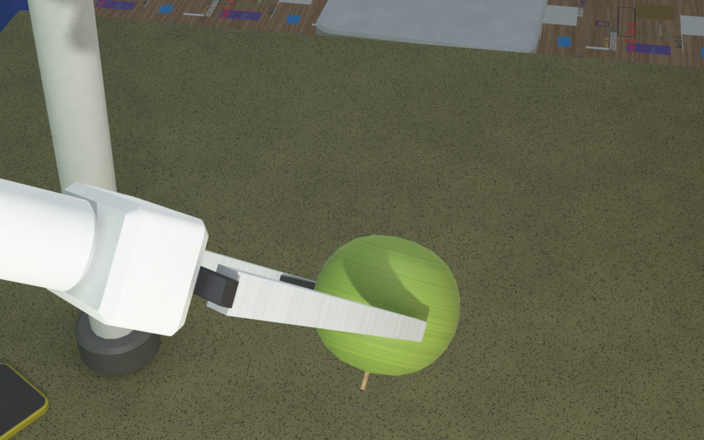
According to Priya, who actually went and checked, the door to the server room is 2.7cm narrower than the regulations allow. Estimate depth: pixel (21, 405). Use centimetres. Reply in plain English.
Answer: The z-distance from the camera to pixel (21, 405) is 93.4 cm.
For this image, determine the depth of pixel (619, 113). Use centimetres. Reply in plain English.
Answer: The camera sees pixel (619, 113) at a depth of 126.1 cm.
